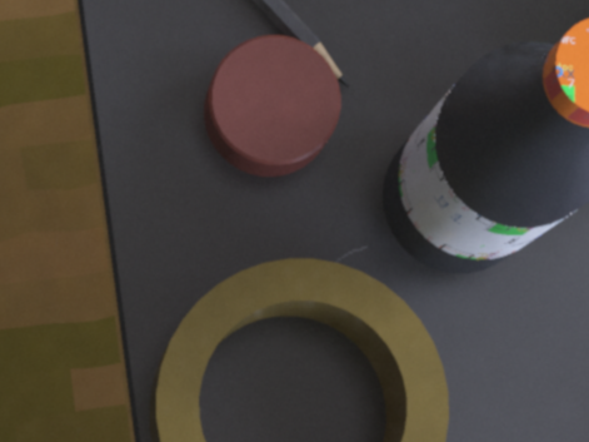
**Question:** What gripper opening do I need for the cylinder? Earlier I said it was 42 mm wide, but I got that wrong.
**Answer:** 50 mm.

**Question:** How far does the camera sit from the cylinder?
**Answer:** 856 mm.

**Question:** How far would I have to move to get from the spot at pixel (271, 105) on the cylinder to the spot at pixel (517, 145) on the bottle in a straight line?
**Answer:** 161 mm.

